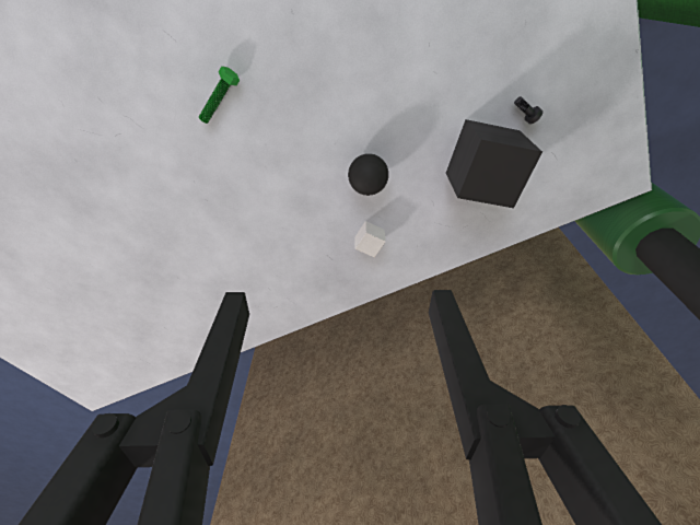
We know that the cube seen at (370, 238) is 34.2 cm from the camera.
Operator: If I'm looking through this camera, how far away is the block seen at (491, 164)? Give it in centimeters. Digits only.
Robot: 27.3
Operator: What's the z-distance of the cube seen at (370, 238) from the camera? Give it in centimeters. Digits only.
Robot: 34.2
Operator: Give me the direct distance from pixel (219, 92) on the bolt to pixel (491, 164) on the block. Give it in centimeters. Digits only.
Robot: 20.4
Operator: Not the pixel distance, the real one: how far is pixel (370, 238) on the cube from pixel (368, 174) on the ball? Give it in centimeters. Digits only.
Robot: 6.8
